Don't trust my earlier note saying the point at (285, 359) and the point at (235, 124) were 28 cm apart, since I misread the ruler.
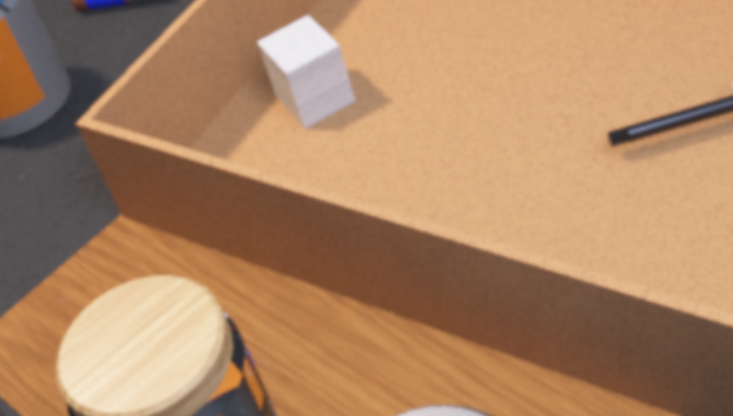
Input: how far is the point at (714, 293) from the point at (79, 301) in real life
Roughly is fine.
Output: 33 cm
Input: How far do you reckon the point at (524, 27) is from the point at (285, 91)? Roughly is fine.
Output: 15 cm
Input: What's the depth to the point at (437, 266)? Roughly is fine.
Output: 54 cm
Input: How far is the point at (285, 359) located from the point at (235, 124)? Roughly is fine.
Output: 18 cm
